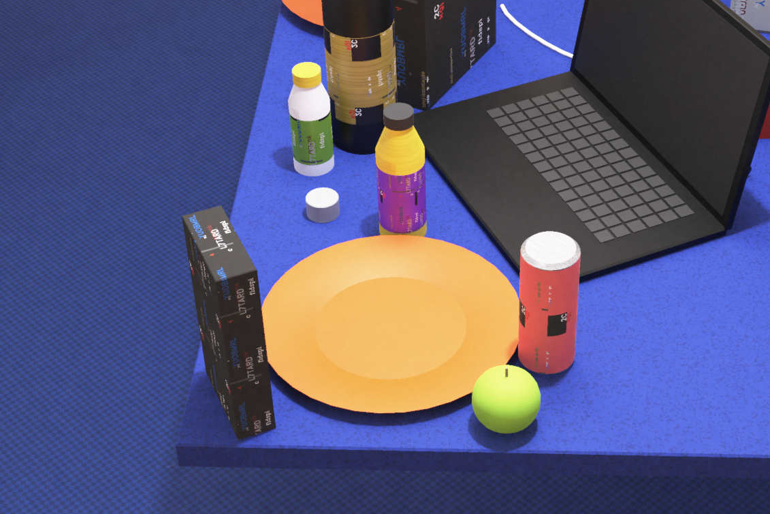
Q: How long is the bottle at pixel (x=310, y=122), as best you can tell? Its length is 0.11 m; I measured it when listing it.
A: 0.11 m
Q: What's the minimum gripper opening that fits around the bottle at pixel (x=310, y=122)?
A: 0.04 m
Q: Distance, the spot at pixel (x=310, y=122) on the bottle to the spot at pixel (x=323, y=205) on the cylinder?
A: 0.08 m
